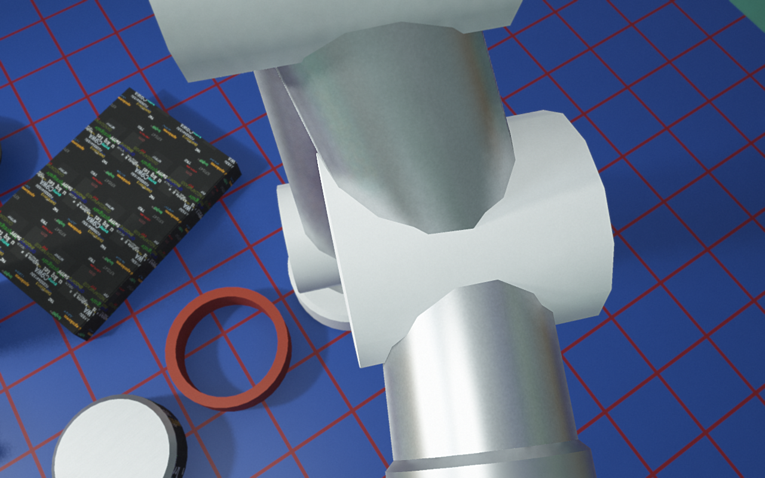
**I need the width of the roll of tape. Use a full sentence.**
The roll of tape has a width of 90 mm.

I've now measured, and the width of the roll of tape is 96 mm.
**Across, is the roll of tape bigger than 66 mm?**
Yes

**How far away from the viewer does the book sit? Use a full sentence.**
In camera coordinates, the book has a depth of 542 mm.

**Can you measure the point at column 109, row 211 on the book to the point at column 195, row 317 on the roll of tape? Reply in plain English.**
Straight-line distance, the point at column 109, row 211 on the book to the point at column 195, row 317 on the roll of tape: 123 mm.

